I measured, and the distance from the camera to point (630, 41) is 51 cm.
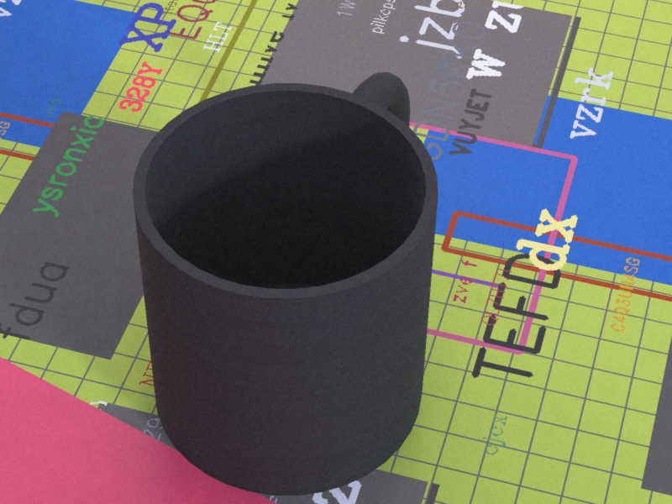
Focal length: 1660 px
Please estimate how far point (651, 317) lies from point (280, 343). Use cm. 12.5
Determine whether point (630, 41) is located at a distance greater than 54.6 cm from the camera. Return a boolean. False
